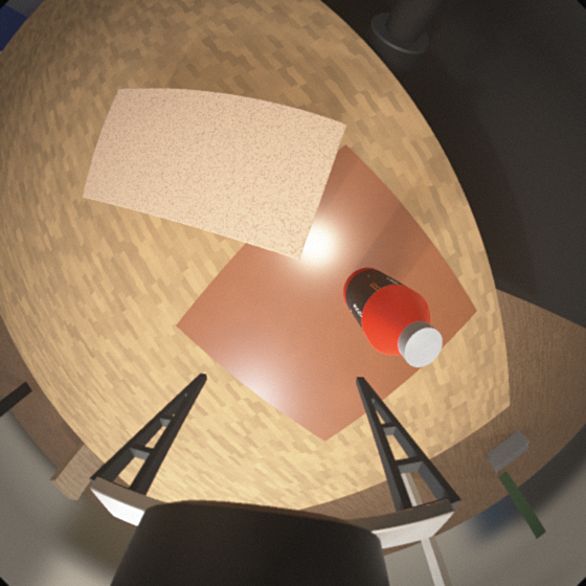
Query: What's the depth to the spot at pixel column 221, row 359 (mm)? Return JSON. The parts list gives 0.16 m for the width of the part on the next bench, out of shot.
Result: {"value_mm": 332}
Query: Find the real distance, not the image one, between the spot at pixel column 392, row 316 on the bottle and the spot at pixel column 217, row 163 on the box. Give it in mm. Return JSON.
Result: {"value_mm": 192}
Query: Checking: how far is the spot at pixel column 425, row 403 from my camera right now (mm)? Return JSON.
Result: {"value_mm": 353}
